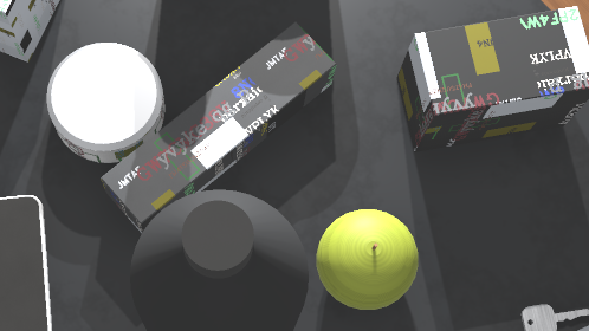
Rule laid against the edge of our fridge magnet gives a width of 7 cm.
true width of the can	9 cm
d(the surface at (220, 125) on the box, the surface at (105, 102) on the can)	9 cm
